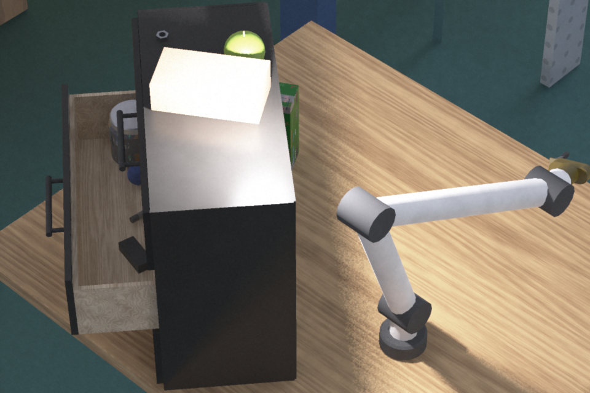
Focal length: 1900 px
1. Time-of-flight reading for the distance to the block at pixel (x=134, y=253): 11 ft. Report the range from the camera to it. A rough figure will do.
11 ft.
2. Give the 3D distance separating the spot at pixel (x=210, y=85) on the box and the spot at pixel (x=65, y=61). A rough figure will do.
8 ft.
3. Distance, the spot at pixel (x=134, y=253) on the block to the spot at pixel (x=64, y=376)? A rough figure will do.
4 ft.
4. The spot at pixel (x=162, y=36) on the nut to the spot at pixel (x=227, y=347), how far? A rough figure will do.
2 ft.
